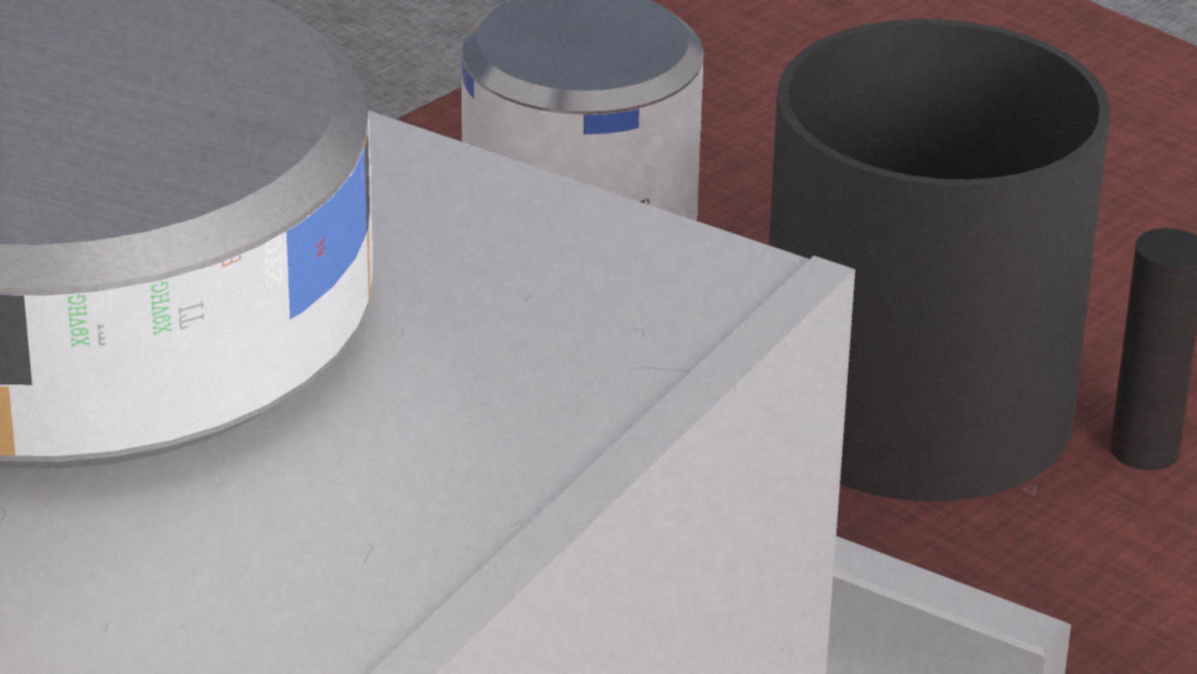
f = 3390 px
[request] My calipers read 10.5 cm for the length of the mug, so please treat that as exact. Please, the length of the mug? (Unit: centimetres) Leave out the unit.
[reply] 10.5
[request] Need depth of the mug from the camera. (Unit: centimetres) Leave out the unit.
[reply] 69.1
